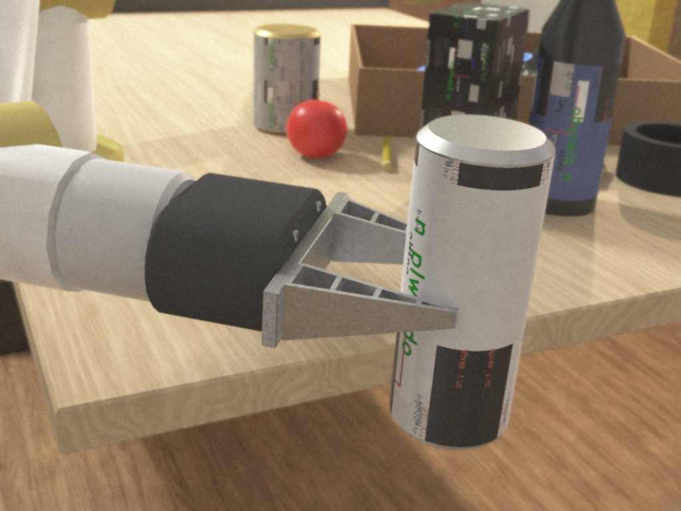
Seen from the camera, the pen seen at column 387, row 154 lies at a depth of 88.4 cm.
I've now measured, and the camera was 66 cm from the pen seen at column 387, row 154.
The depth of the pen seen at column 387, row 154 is 66 cm.
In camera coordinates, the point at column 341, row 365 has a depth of 39.9 cm.
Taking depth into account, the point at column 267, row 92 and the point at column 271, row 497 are 58.4 cm apart.
